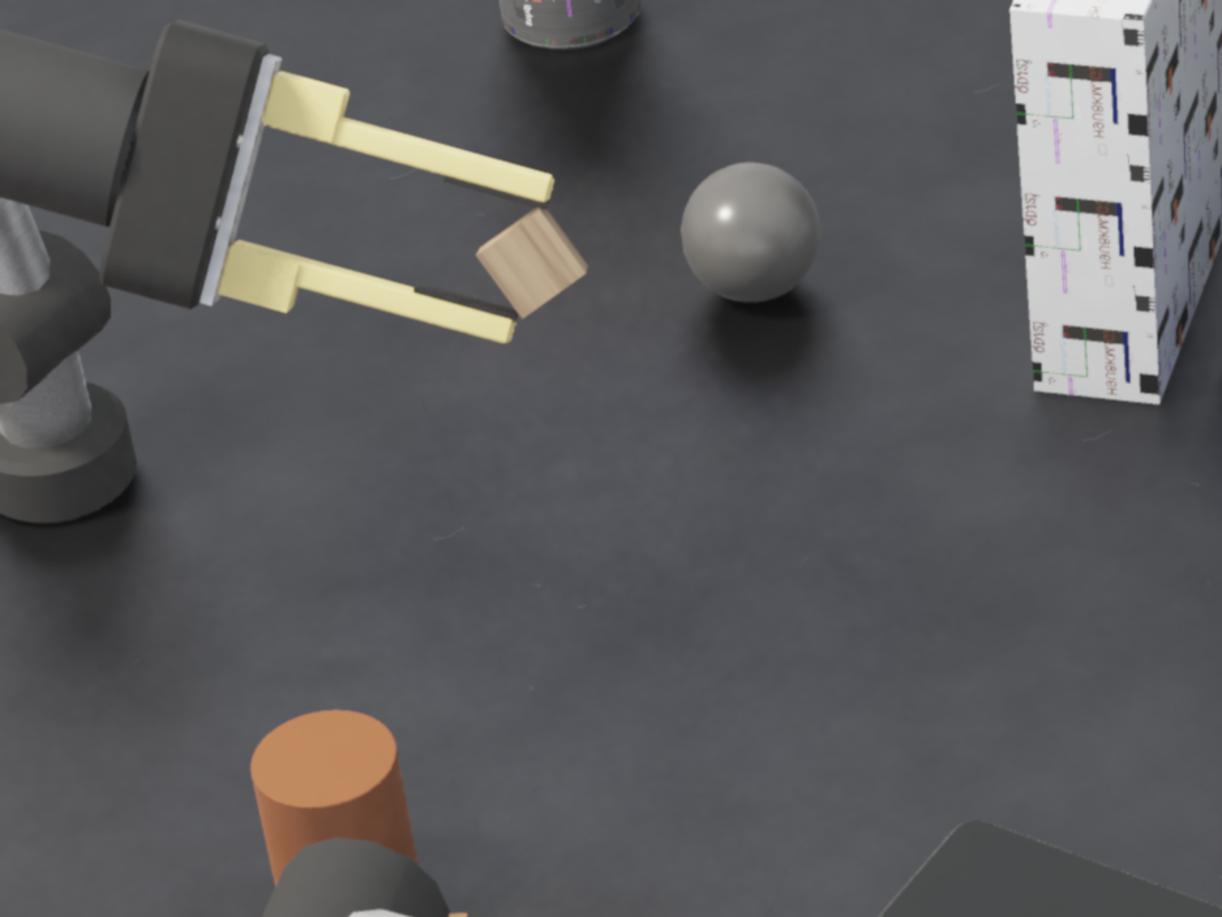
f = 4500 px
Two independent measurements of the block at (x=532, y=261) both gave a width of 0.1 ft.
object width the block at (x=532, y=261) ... 0.1 ft
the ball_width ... 0.2 ft
